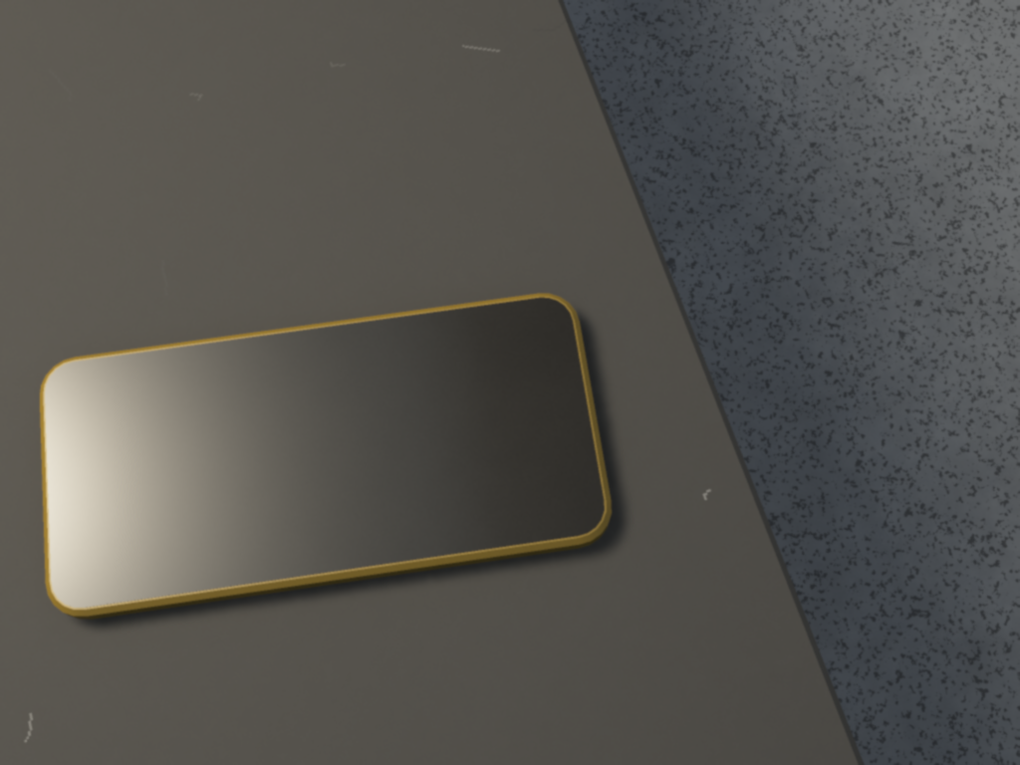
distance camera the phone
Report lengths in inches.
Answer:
14.3 inches.
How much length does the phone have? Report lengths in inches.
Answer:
6 inches.
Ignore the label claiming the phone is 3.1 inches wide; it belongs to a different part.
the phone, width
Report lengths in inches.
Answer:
2.9 inches.
